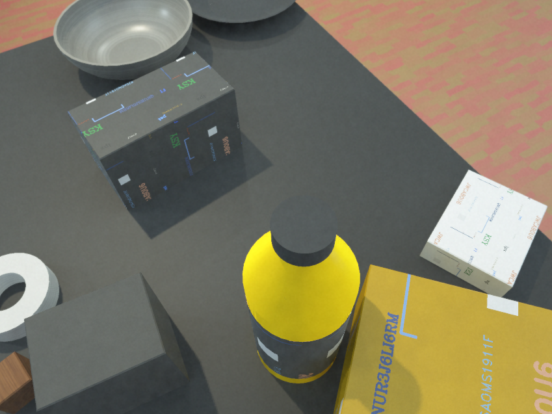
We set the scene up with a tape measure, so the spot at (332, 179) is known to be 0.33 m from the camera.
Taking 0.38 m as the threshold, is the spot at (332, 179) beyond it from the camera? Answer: no
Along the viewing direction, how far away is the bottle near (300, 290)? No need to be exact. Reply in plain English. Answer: The camera sees the bottle near (300, 290) at a depth of 0.16 m.
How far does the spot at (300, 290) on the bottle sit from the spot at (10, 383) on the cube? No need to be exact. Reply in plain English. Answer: The 3D distance between the spot at (10, 383) on the cube and the spot at (300, 290) on the bottle comes to 0.18 m.
